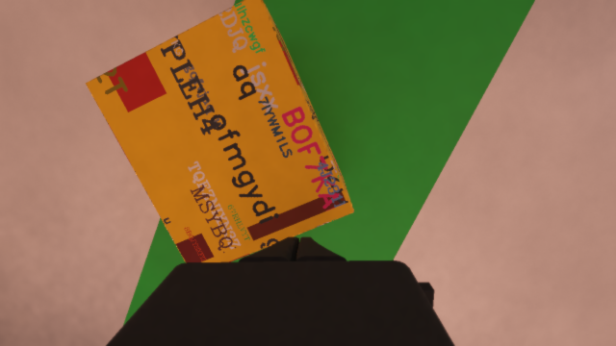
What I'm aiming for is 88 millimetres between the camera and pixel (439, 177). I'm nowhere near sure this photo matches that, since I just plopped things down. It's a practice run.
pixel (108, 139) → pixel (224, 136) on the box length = 167 millimetres.
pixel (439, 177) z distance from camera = 253 millimetres.
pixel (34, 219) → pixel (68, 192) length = 47 millimetres.
